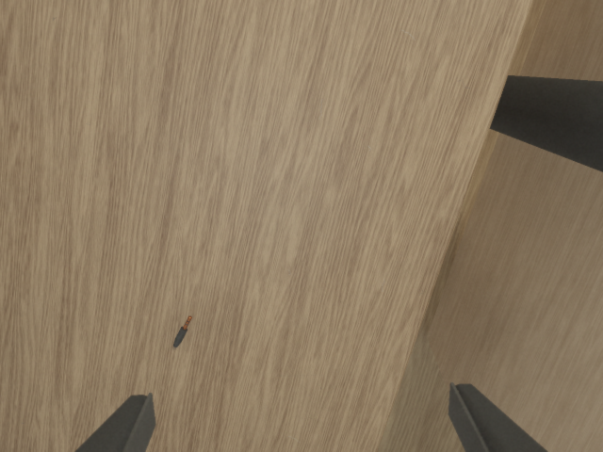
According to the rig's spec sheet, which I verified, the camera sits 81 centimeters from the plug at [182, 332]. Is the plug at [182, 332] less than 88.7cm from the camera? Yes
